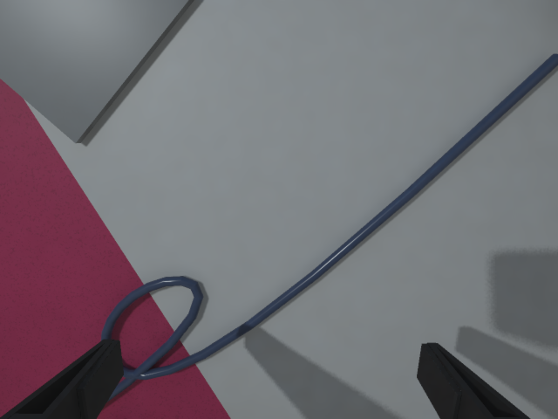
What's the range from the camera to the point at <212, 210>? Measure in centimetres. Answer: 13.3 cm
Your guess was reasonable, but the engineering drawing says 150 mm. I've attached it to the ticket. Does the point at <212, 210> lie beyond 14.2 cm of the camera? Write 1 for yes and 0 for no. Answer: 1
